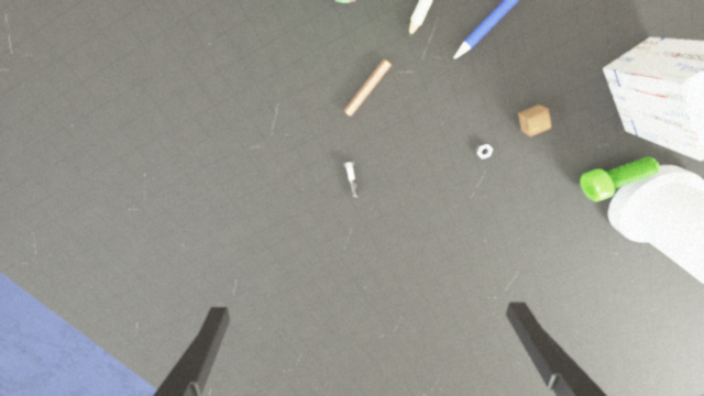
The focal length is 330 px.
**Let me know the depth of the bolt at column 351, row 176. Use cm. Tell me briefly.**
About 34.9 cm from the camera.

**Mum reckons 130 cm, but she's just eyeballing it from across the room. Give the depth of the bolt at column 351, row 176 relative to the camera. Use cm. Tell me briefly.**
34.9 cm from the camera.

